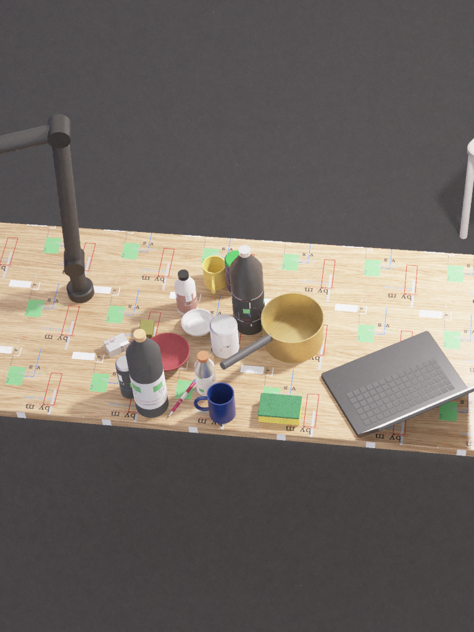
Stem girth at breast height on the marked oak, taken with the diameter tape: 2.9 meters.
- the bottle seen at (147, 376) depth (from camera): 3.55 meters
